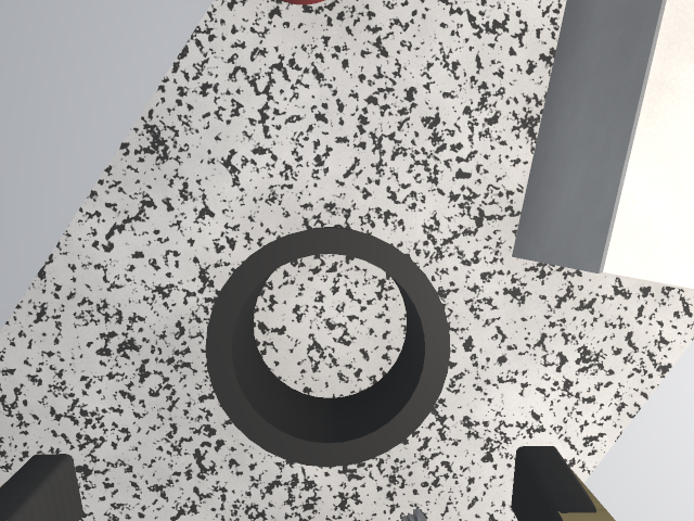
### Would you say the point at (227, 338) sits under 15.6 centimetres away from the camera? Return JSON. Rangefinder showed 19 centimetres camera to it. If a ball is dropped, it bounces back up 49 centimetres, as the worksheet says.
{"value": false}

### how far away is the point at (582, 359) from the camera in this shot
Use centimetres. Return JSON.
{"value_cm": 24.7}

